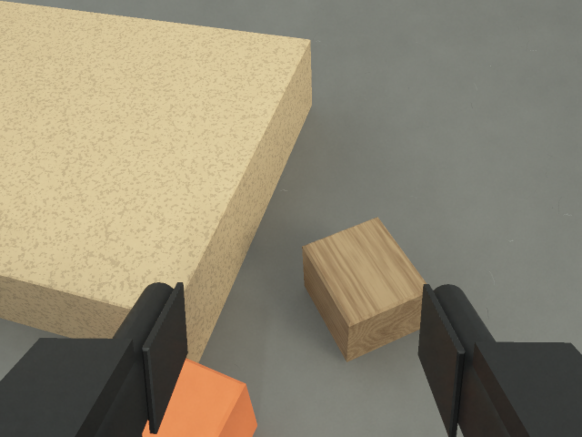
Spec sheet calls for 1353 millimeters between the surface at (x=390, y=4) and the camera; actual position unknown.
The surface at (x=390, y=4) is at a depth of 459 millimeters.
